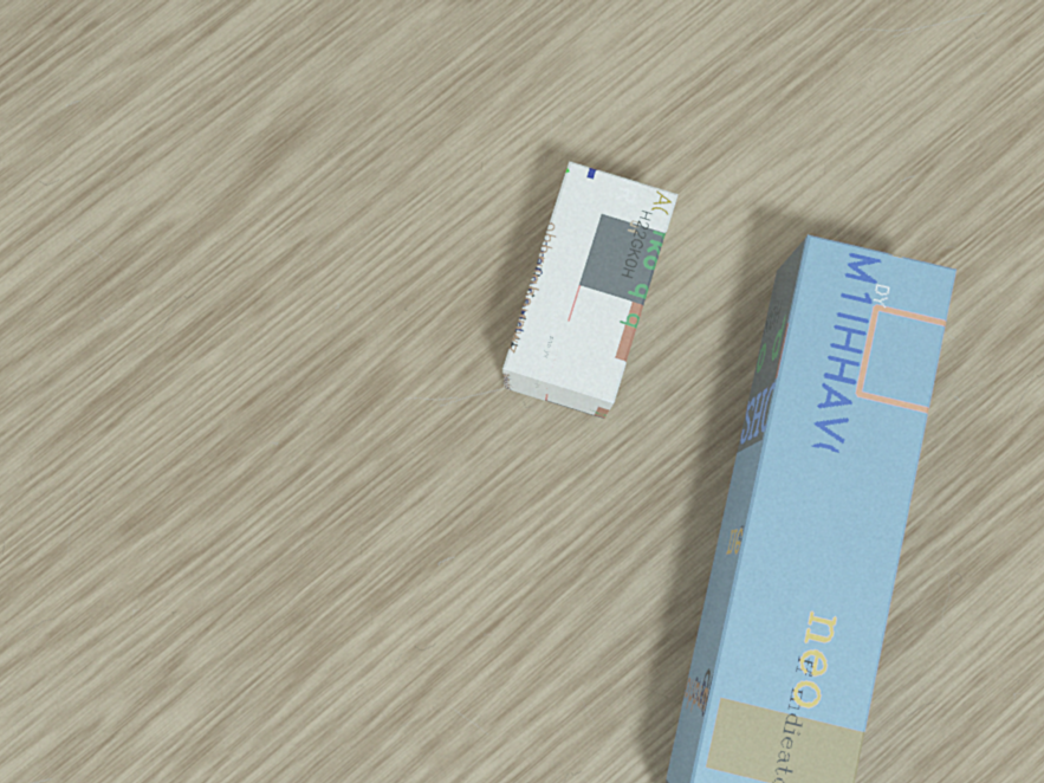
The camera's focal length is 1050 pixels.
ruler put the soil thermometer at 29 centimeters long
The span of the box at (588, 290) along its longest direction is 7 centimeters.
